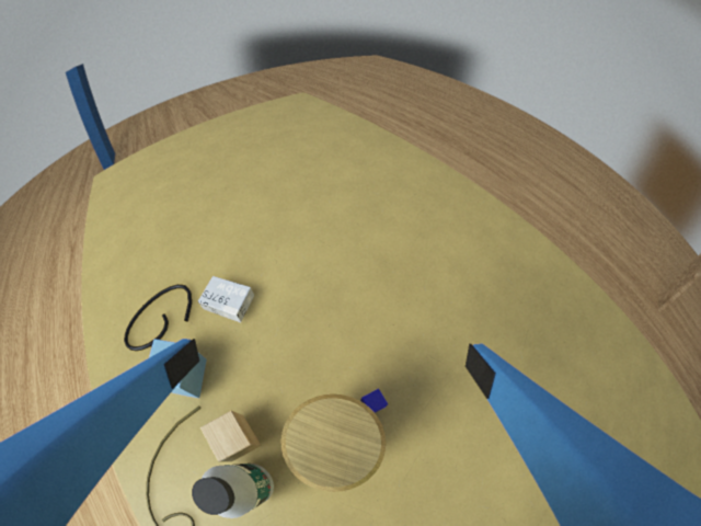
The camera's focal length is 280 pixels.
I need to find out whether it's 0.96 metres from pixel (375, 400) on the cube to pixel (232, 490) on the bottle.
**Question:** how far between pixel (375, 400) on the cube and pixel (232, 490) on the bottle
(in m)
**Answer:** 0.166

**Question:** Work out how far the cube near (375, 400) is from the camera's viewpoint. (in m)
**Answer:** 0.262

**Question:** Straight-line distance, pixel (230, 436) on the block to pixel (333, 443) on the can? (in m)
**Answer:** 0.123

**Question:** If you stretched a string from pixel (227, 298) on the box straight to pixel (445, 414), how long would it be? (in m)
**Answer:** 0.299

